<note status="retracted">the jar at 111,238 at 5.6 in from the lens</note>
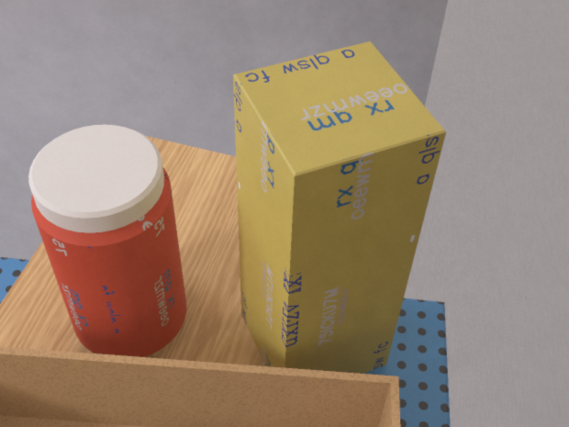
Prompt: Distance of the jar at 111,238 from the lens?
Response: about 14.3 in

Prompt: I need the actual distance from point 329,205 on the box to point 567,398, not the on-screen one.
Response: about 52.6 in

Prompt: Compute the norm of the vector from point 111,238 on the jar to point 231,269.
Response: about 5.8 in

